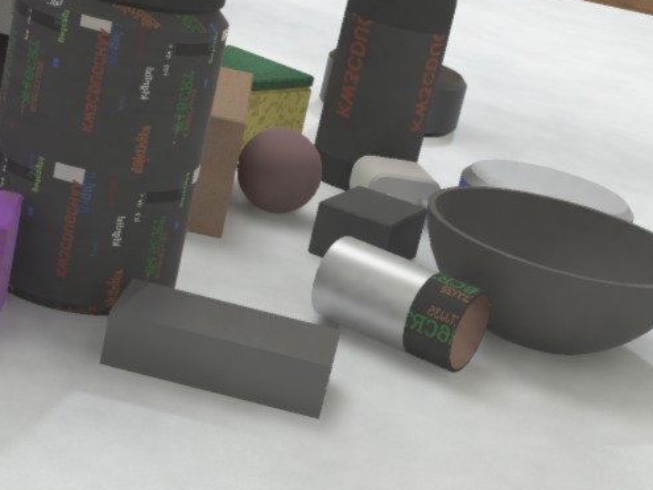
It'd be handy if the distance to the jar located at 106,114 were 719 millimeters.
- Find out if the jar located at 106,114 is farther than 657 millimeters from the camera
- No.
